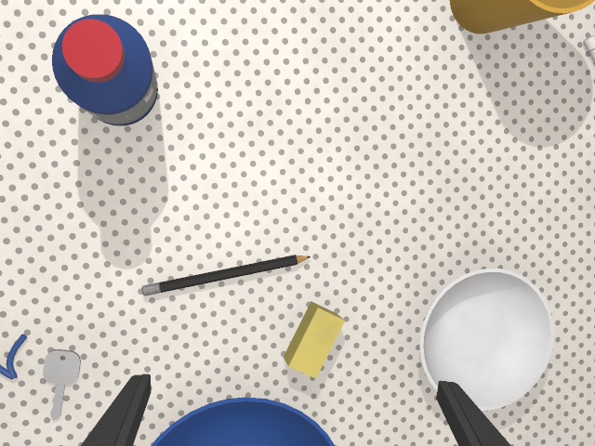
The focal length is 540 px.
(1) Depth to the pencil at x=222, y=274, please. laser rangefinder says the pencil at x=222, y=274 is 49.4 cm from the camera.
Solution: 49.4 cm.
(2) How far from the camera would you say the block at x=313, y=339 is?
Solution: 50 cm.
